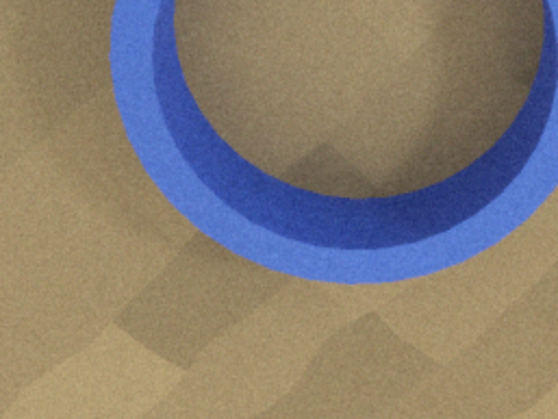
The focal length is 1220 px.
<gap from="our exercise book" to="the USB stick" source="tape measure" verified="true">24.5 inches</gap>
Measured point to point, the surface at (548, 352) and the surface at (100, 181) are 4.2 inches apart.
